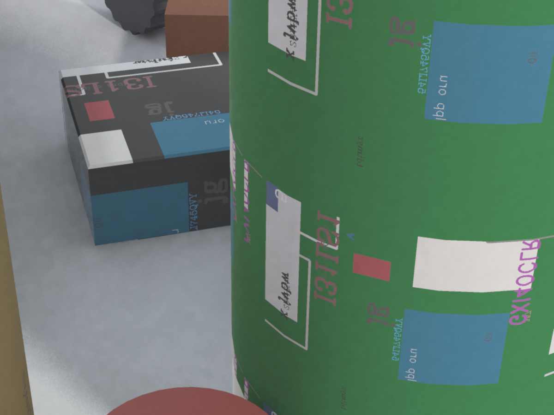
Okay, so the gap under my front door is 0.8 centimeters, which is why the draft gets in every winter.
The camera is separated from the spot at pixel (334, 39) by 17.4 centimeters.
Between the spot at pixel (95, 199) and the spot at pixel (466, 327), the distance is 18 centimeters.
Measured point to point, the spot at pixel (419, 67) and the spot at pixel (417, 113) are 0.8 centimeters apart.
